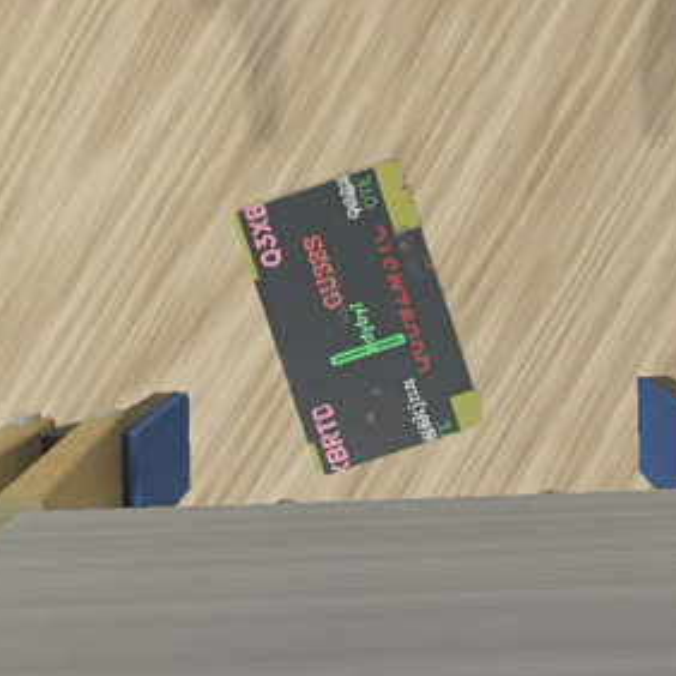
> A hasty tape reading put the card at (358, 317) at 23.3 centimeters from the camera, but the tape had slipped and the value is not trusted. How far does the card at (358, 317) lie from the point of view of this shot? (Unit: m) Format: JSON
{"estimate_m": 0.221}
